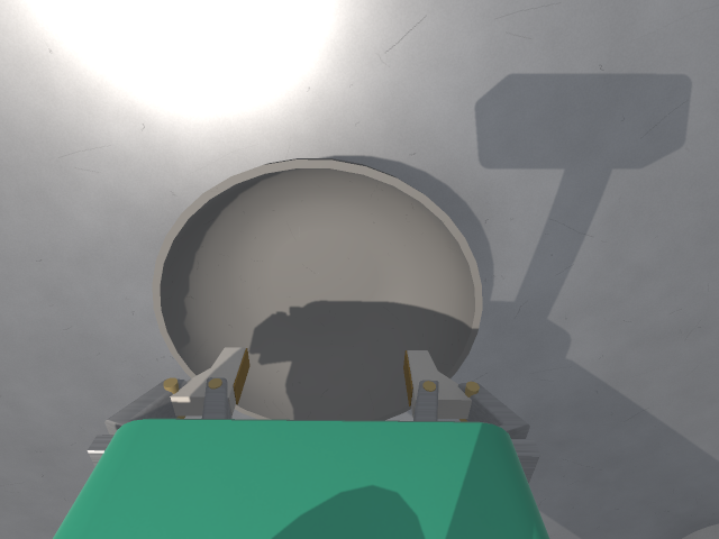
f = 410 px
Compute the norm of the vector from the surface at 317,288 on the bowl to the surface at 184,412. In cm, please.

8.6 cm

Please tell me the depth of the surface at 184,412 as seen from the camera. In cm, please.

14.1 cm

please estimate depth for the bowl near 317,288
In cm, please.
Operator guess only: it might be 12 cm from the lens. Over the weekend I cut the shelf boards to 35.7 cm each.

20.6 cm

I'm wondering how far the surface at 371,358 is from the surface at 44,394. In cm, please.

19.9 cm

